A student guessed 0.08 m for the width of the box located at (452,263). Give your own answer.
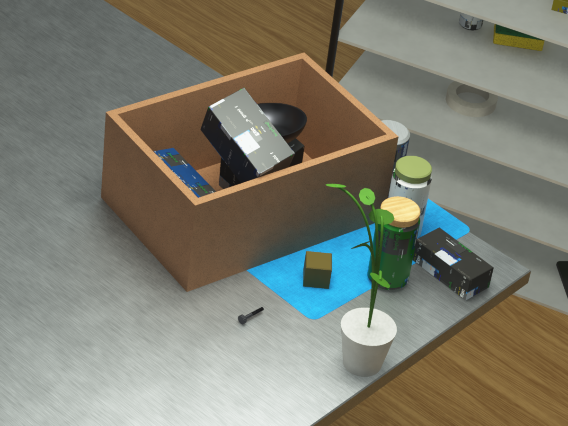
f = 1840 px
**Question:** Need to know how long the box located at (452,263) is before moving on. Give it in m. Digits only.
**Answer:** 0.13

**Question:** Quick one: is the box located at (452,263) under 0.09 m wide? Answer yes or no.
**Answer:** yes

